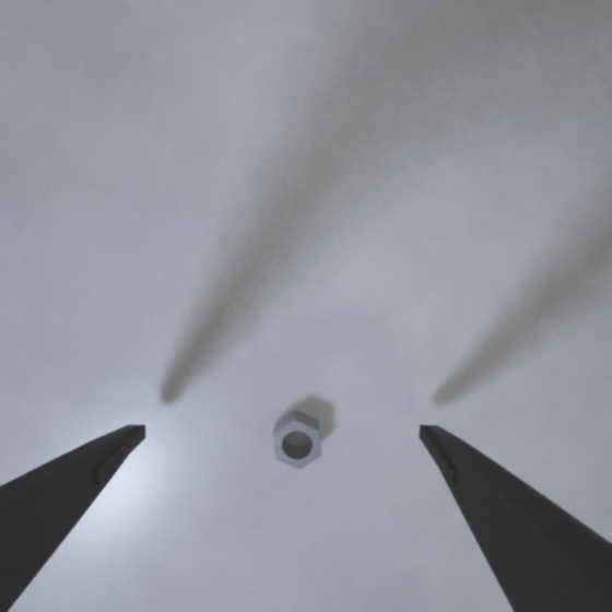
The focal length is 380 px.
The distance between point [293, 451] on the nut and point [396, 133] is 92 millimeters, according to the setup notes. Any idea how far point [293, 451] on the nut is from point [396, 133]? 92 millimeters.
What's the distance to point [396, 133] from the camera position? 99 millimeters.
